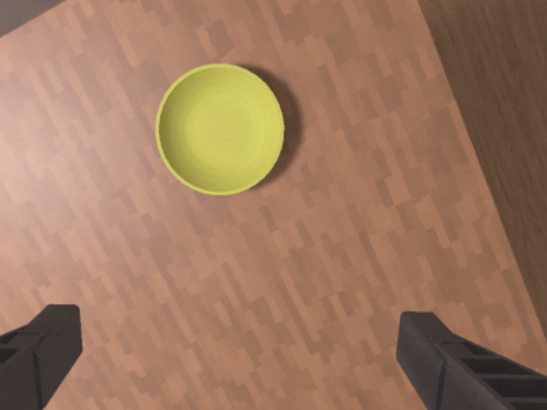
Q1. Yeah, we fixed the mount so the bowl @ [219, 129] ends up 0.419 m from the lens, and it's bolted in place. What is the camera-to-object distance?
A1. That's 0.419 m.

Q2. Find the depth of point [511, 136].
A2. 1.372 m from the camera.

